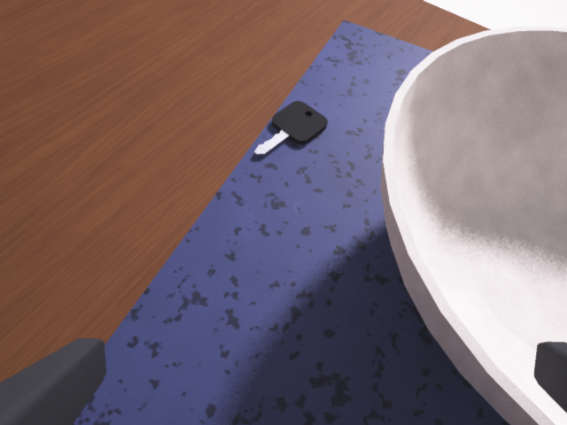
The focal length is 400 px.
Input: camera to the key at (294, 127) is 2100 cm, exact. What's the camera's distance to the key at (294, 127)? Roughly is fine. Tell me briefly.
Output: I think there's been a mix-up: it looks like 21 cm, not 2100 cm.
